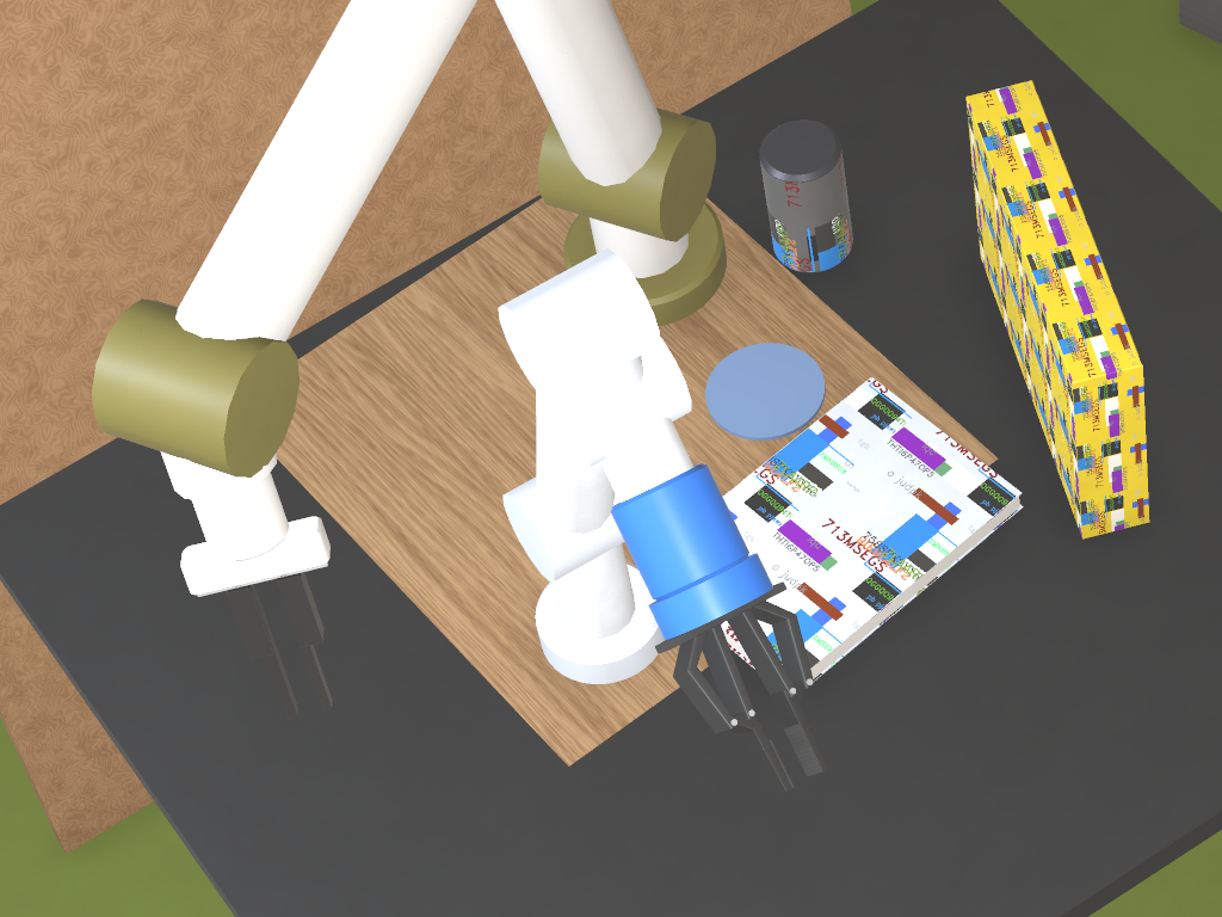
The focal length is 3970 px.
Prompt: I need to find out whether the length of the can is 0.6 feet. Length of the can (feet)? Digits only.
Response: 0.4

